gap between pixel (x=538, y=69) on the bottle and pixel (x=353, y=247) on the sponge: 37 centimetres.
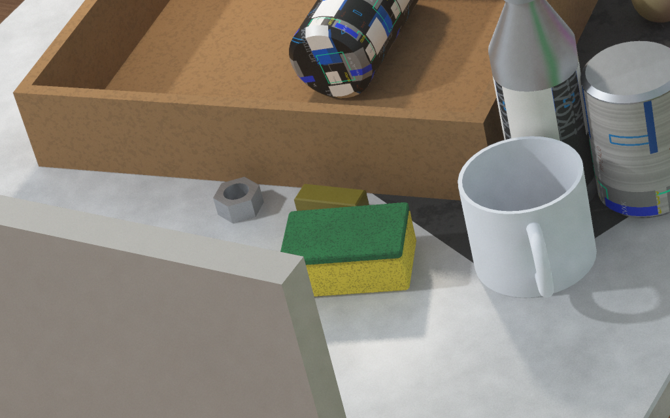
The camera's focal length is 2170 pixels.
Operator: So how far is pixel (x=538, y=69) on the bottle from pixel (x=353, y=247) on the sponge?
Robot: 37 centimetres.
